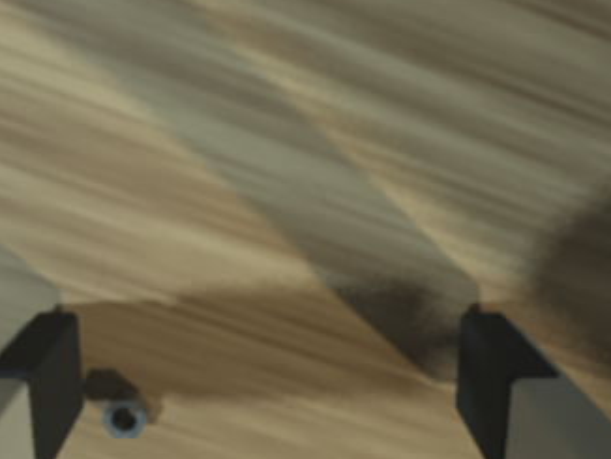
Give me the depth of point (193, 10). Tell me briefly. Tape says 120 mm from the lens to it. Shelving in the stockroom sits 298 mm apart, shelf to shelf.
120 mm.
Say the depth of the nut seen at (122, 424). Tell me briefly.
That's 141 mm.
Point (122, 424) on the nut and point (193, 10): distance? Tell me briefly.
I get 99 mm.
